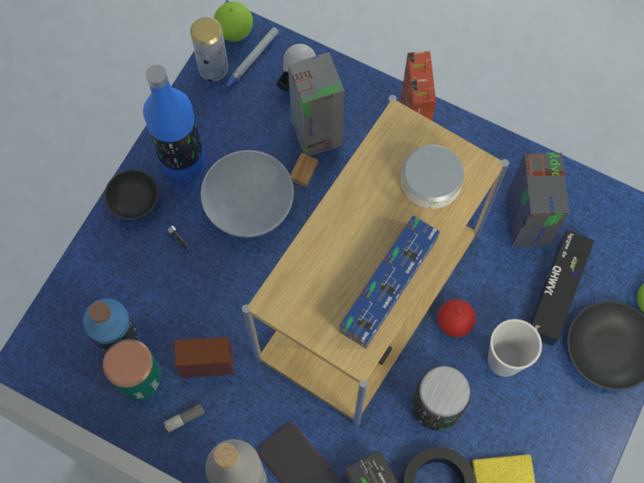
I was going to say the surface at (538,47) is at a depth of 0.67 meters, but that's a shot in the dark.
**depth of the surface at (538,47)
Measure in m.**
2.76

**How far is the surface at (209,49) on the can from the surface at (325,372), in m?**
0.57

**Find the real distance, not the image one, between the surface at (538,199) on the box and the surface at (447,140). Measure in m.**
0.21

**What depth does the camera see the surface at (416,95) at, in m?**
1.64

